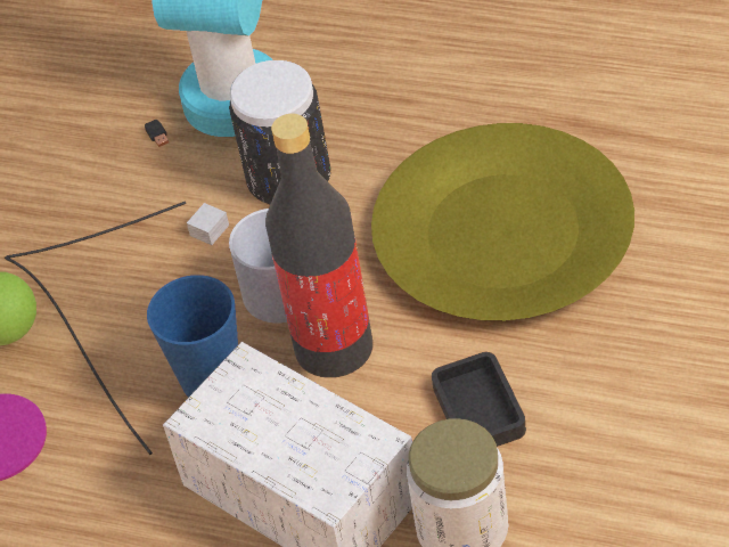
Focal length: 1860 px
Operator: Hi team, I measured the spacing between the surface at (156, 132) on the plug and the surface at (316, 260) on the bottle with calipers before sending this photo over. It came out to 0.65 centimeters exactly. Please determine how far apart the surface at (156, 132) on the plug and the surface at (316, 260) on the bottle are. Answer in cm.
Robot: It looks closer to 42 centimeters, so I'd double-check that 0.65 centimeters.
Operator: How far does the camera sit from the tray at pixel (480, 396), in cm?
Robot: 172 centimeters
